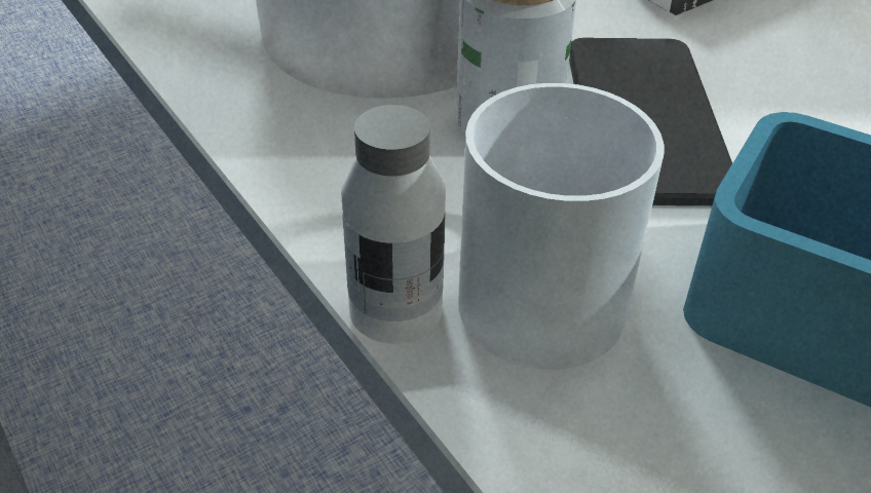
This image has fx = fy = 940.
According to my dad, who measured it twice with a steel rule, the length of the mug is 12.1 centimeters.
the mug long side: 12.1 centimeters.
